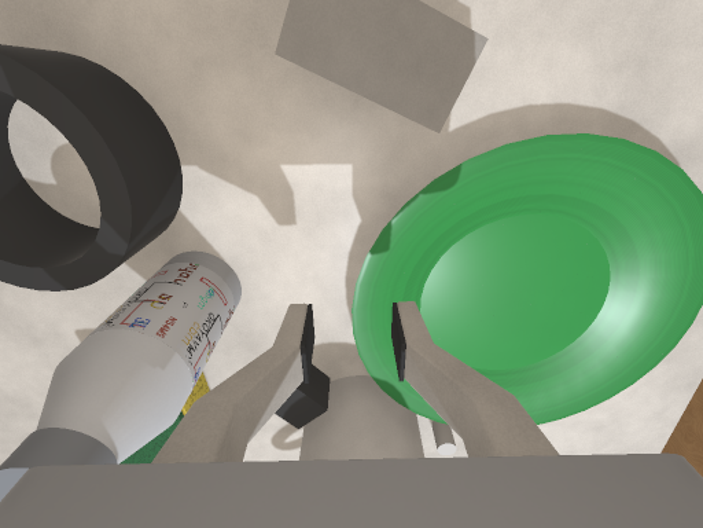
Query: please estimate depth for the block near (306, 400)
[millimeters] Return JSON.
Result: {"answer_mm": 222}
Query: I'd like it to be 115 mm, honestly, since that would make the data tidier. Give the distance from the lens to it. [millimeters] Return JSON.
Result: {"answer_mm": 222}
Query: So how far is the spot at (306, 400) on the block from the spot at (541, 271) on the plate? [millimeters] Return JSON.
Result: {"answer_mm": 169}
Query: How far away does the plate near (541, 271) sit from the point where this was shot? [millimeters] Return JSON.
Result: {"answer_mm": 204}
